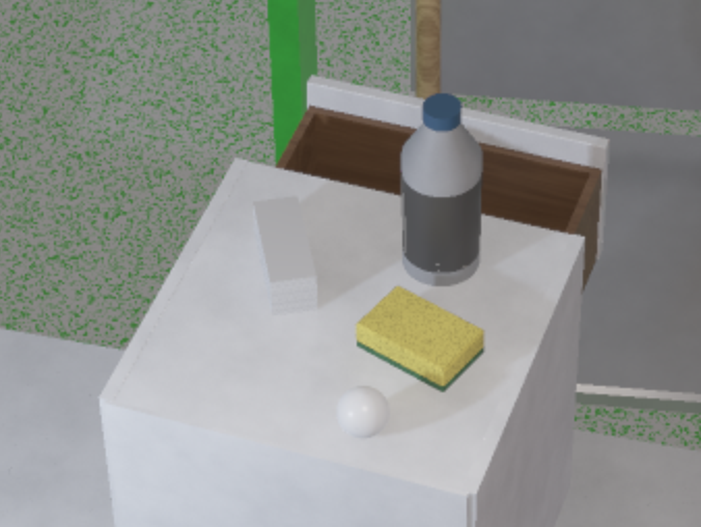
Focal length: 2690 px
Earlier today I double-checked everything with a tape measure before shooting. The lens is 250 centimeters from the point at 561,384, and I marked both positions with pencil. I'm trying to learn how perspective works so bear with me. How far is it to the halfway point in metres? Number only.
1.25
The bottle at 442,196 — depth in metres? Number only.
2.33
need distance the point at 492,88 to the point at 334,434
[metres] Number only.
1.27
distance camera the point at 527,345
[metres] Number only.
2.35
